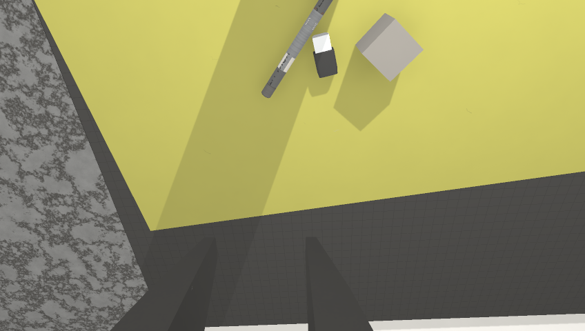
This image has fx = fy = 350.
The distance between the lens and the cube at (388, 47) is 31.4 cm.
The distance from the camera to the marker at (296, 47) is 34.2 cm.
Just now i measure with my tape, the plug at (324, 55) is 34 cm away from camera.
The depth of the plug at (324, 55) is 34 cm.
